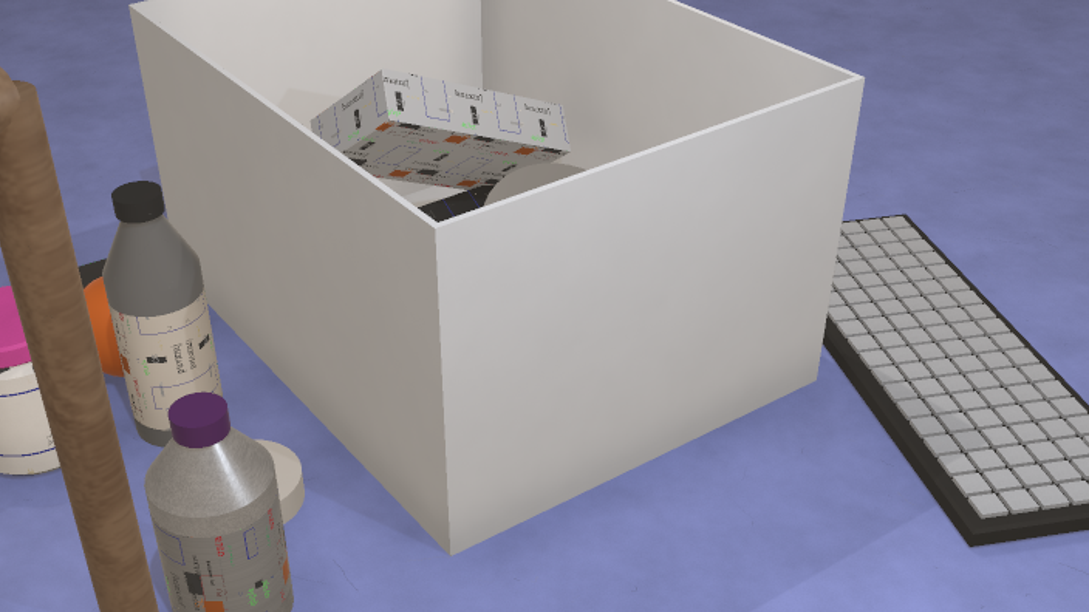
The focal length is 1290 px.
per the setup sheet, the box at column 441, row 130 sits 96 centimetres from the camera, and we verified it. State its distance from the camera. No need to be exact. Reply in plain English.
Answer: The depth is 96 centimetres.
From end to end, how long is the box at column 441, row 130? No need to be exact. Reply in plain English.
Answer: 20 centimetres.
